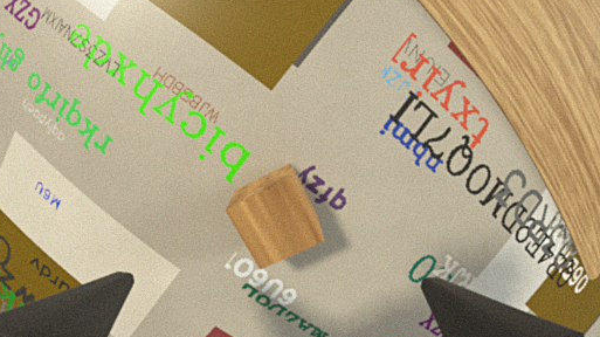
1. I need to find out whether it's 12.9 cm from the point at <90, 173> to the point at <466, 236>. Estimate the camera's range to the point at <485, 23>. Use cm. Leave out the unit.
15.2
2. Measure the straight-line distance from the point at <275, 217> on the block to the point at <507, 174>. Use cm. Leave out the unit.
12.7
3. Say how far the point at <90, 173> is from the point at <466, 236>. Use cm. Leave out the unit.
20.1
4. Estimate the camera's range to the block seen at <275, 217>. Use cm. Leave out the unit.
13.8
